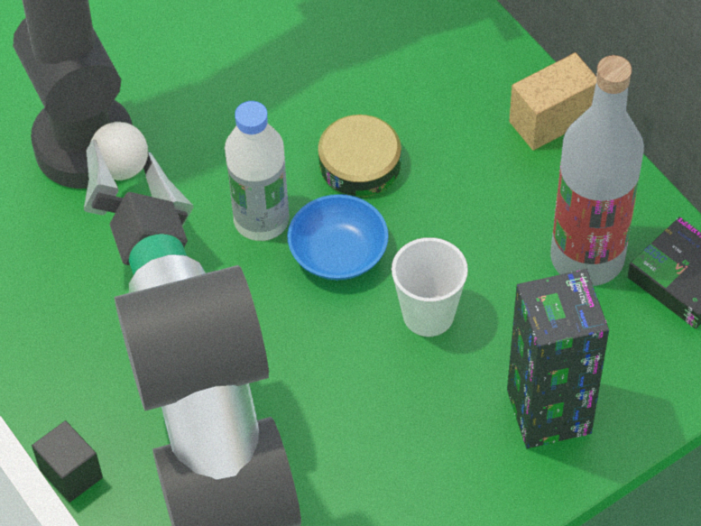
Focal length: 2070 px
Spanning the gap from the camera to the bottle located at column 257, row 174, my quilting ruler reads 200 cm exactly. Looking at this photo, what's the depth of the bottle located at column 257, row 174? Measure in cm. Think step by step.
Depth ~ 200.0 cm (given)
There's nothing to calculate: the depth is 200.0 cm.
